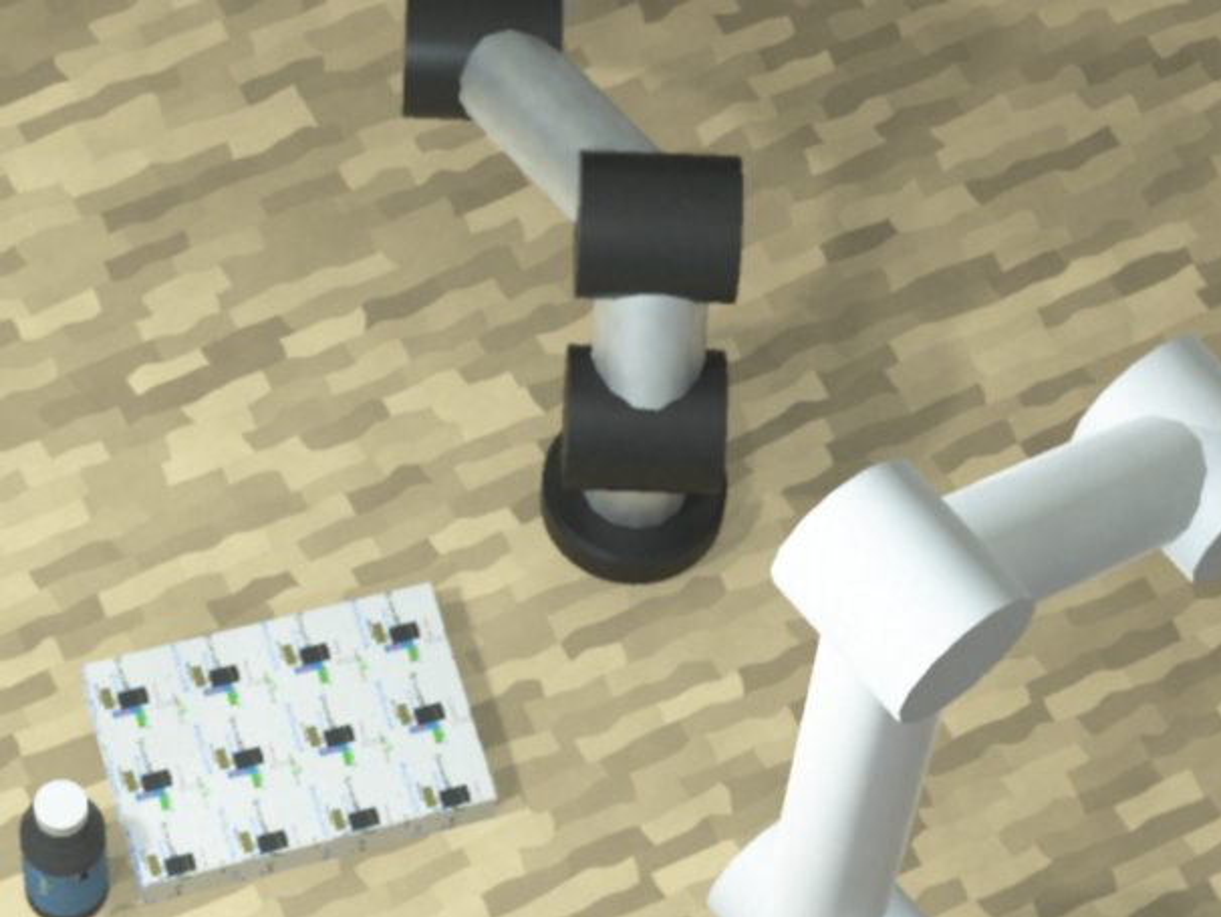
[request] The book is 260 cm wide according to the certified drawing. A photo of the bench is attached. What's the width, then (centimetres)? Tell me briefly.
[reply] About 16 cm, going by the photo. Is 260 cm a typo?
